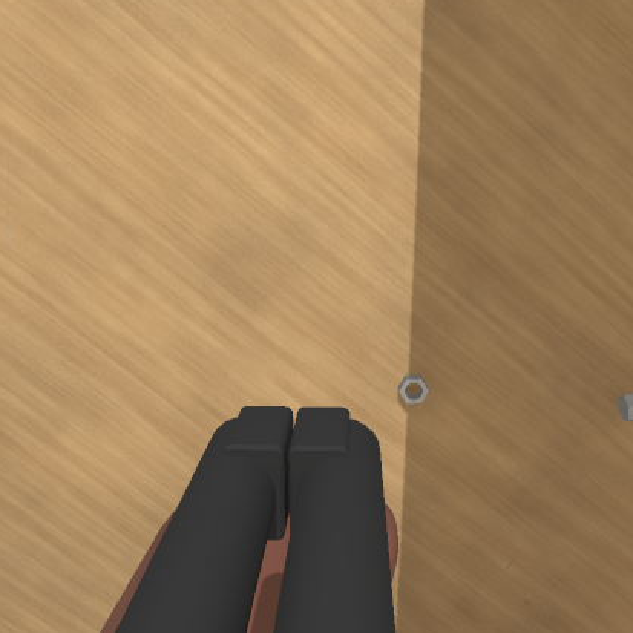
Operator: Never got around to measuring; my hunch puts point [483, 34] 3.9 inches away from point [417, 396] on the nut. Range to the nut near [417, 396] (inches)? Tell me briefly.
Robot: 8.4 inches.
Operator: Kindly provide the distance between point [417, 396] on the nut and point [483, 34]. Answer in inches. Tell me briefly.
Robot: Approximately 5.1 inches.
